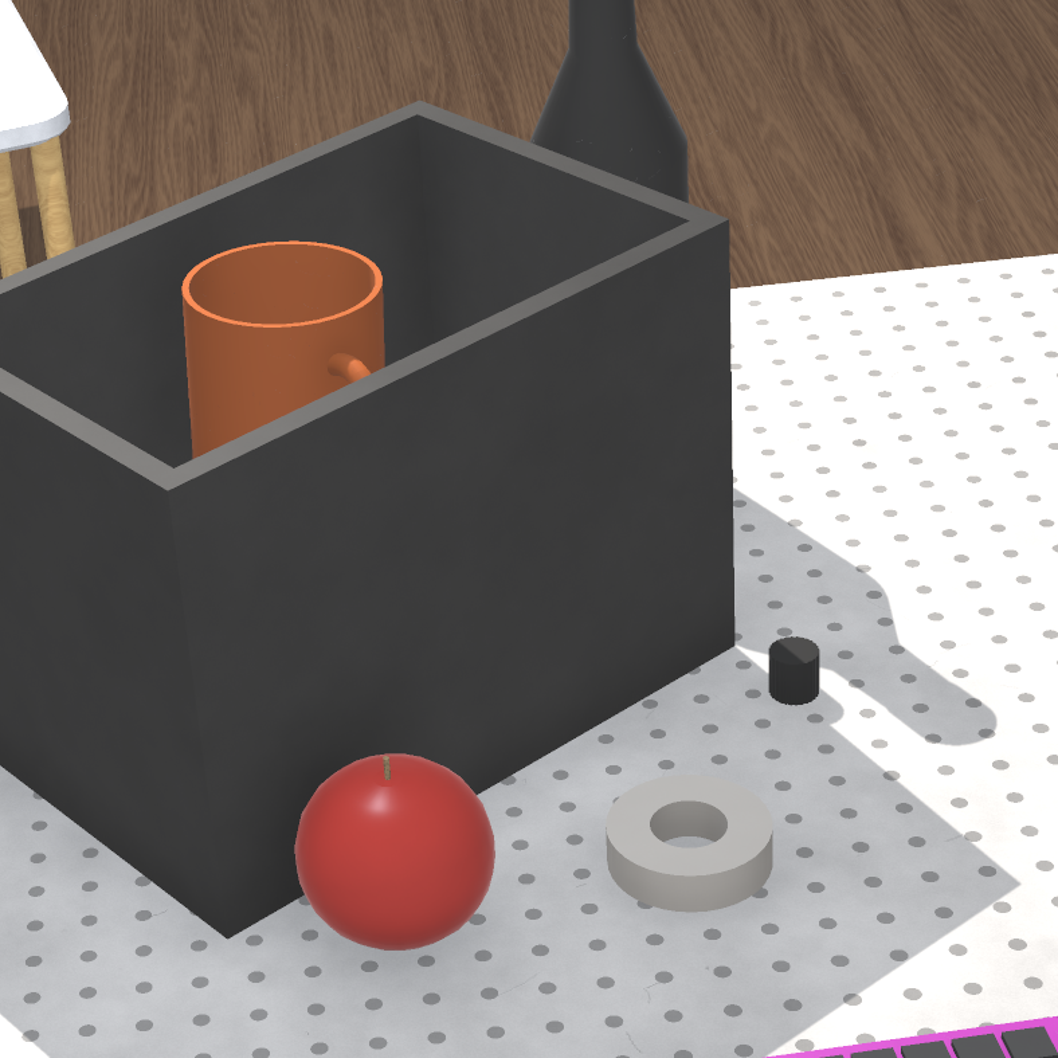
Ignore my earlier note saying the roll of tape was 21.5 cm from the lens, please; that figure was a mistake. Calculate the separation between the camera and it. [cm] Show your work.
Real span ≈ 6.7 cm
Endpoints: (607, 843), (772, 843)
Span in the image = 772 − 607 = 165 px
Focal length ≈ 2870 px
Depth = focal length × real span / span in the image = 2870 × 6.7 / 165 = 116.5 cm
